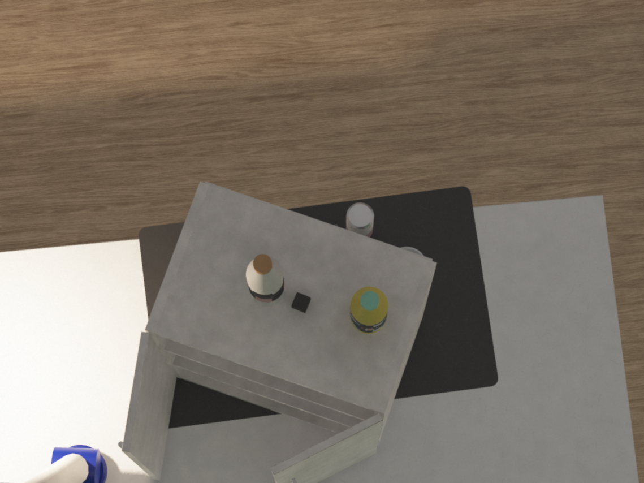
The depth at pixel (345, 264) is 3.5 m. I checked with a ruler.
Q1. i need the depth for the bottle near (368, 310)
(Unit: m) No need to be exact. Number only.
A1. 3.3

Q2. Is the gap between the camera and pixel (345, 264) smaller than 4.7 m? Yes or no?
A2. yes

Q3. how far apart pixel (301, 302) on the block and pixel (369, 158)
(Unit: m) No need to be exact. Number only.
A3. 1.4

